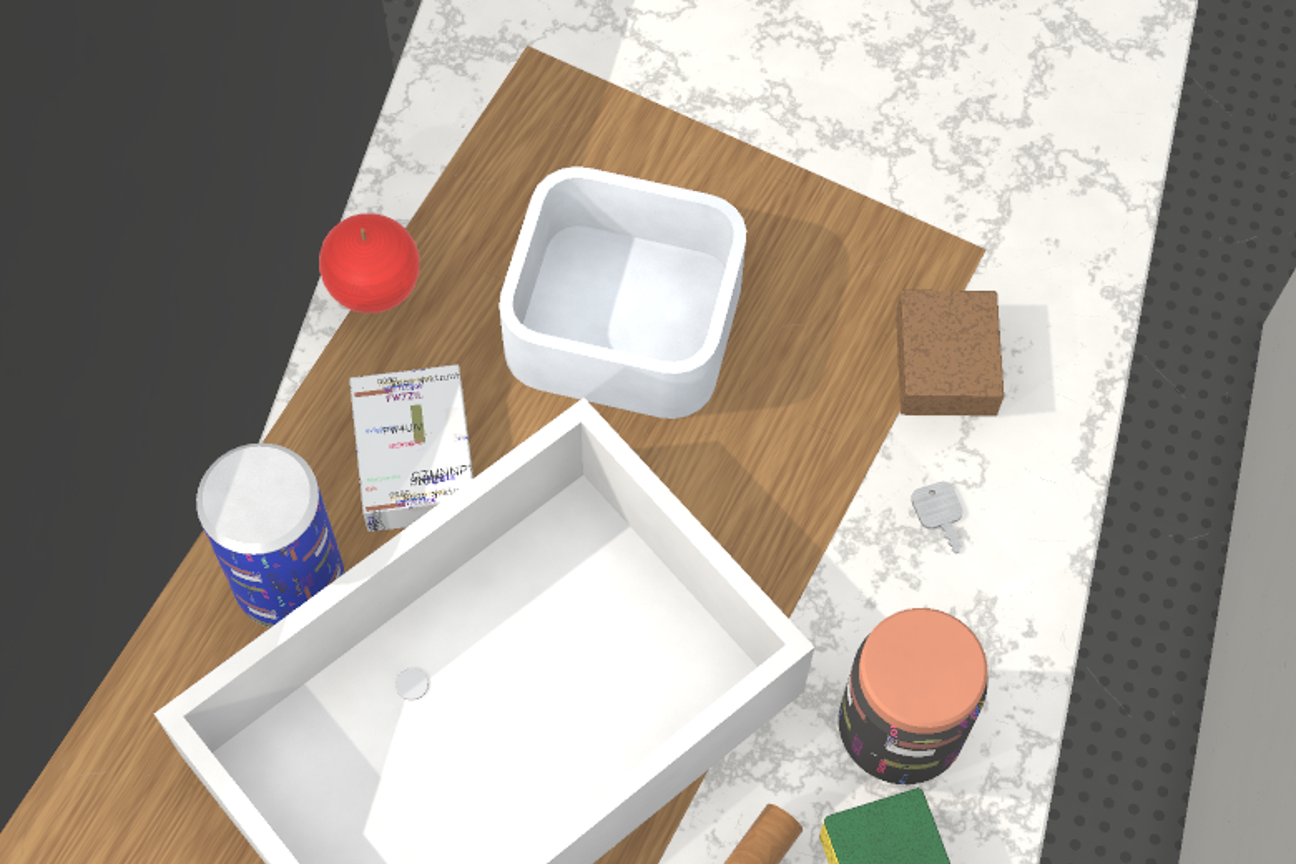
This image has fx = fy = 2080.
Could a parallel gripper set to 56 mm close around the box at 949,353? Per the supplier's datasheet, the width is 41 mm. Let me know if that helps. yep
